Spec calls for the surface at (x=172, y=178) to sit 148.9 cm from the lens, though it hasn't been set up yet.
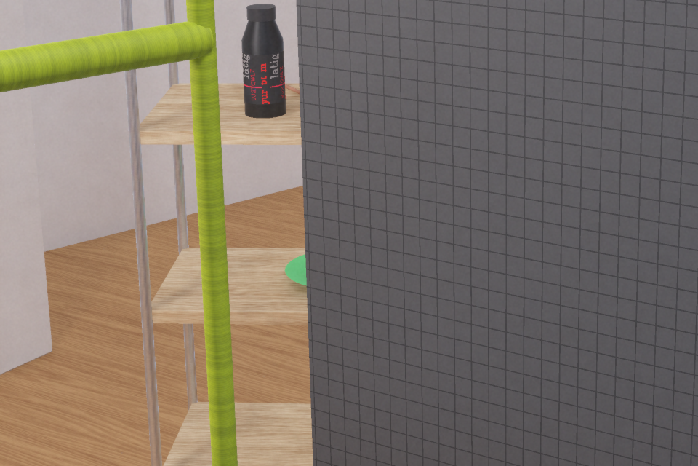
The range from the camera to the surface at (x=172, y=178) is 412.4 cm.
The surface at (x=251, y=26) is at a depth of 181.4 cm.
